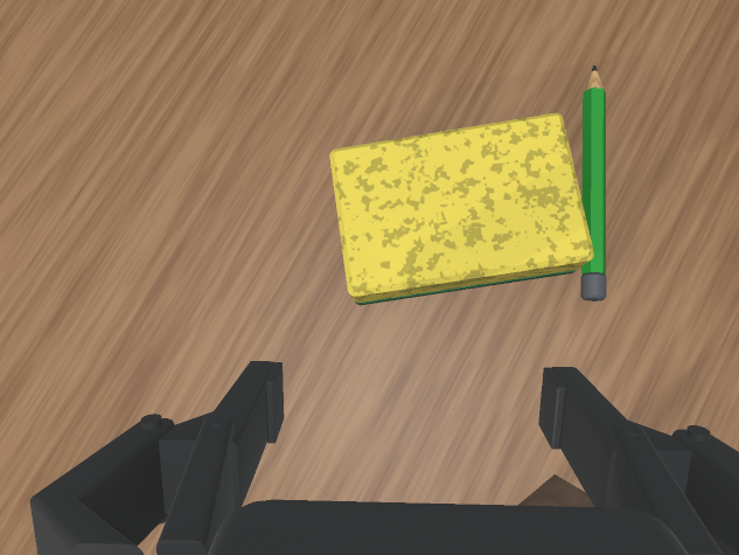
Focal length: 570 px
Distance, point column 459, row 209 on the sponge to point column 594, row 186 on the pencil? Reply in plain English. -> About 5.7 cm.
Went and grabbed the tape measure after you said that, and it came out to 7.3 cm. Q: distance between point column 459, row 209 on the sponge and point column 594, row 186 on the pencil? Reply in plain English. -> According to the information above, 7.3 cm.
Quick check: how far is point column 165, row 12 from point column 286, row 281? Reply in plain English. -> Straight line: 17.6 cm.
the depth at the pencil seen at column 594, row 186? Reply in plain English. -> Depth: 27.9 cm.
